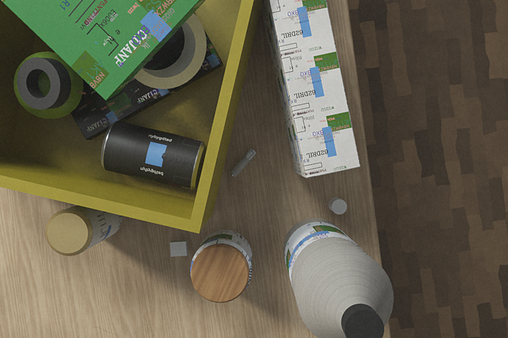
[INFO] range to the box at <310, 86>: 52.8 centimetres
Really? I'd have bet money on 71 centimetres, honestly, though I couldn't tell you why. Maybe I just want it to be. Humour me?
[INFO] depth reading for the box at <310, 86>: 52.8 centimetres
